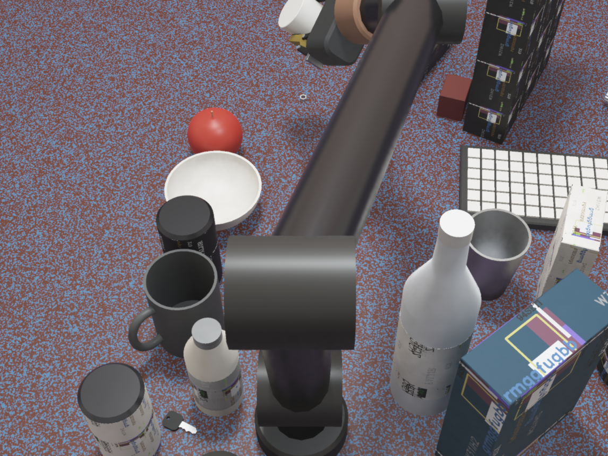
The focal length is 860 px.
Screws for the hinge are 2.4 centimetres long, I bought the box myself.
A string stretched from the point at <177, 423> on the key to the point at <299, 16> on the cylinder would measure 50.9 centimetres.
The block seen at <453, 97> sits 120.6 centimetres from the camera.
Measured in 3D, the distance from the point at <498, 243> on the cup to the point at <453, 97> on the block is 26.2 centimetres.
